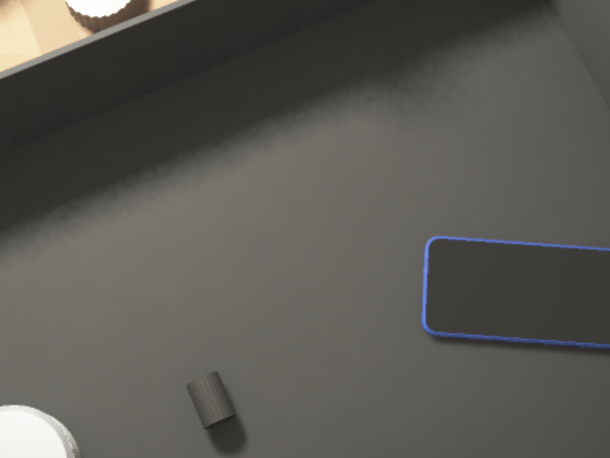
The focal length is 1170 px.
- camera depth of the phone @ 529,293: 826 millimetres
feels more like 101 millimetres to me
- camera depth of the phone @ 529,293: 826 millimetres
